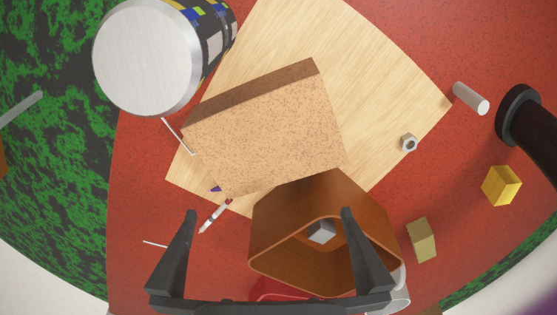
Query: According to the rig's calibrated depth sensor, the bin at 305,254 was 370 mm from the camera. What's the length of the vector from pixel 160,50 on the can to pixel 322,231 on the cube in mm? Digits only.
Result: 288
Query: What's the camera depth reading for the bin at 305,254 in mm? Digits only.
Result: 370
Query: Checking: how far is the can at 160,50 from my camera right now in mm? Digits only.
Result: 103
